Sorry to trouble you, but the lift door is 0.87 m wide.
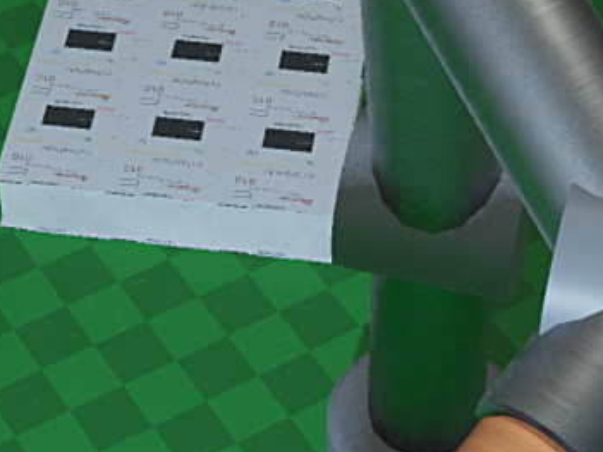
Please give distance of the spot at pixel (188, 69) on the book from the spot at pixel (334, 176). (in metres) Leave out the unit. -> 0.104
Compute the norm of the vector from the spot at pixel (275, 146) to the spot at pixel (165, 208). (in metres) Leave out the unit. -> 0.063
